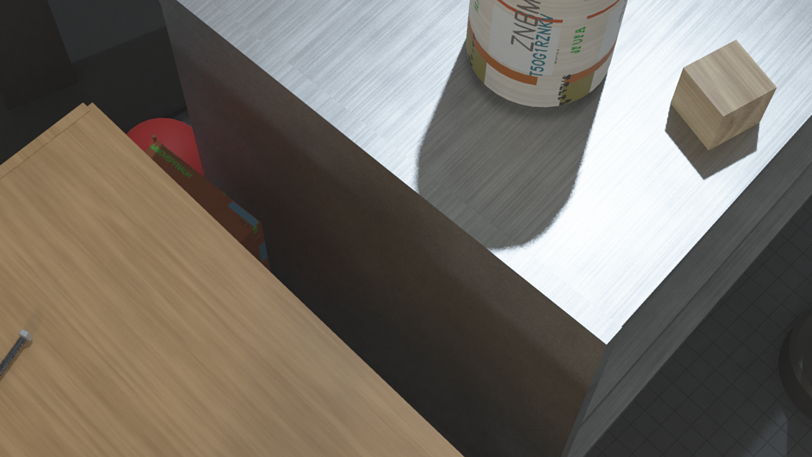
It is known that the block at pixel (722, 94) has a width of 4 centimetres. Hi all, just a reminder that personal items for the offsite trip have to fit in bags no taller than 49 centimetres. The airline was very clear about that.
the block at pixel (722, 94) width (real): 4 centimetres
